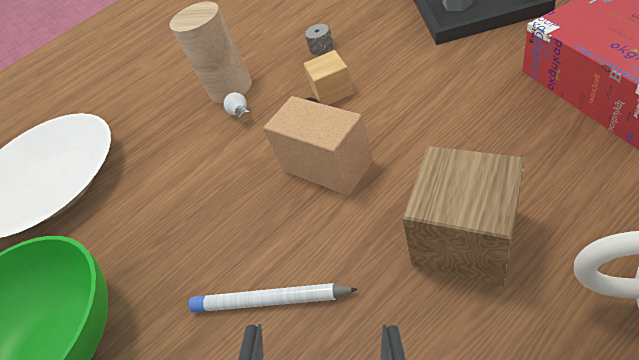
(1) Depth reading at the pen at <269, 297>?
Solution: I'd say 11.1 inches.
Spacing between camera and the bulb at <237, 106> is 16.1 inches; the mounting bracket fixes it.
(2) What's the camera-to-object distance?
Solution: 16.1 inches, as you mentioned.
